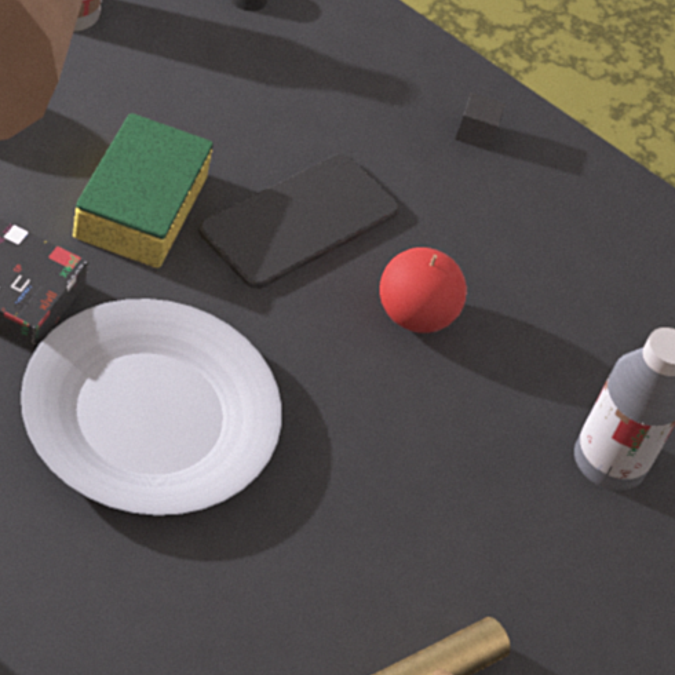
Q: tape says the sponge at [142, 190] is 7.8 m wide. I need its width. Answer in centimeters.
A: 7.8 m can't be right. It looks like about 7.8 cm.
